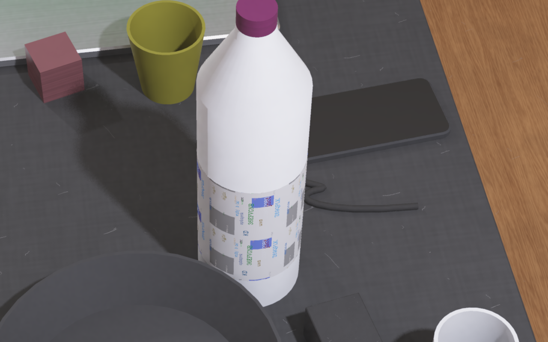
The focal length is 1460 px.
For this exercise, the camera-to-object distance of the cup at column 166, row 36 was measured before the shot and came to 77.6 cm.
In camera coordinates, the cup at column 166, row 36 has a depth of 77.6 cm.
